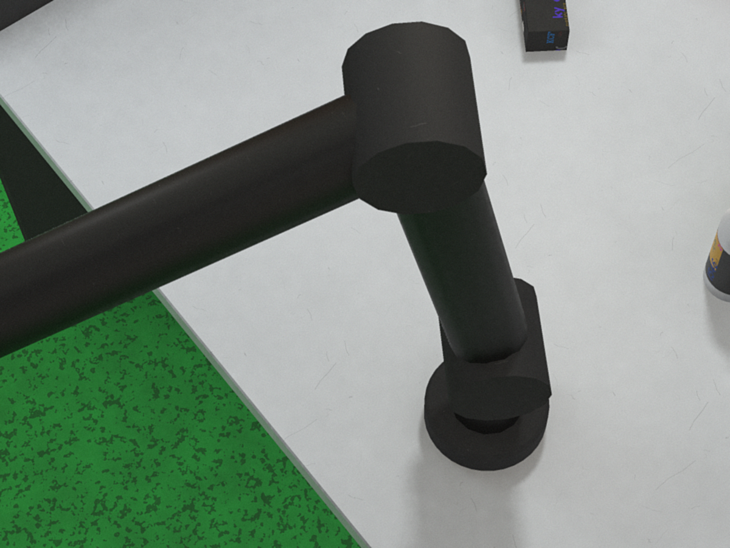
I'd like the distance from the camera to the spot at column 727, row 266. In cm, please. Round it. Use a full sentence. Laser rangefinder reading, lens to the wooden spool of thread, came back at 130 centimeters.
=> The spot at column 727, row 266 is at a depth of 160 centimeters.
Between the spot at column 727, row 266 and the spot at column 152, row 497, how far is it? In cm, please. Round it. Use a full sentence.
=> A straight line from the spot at column 152, row 497 to the spot at column 727, row 266 would be 95 centimeters long.
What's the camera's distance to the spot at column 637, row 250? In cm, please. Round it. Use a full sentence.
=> The range from the camera to the spot at column 637, row 250 is 169 centimeters.
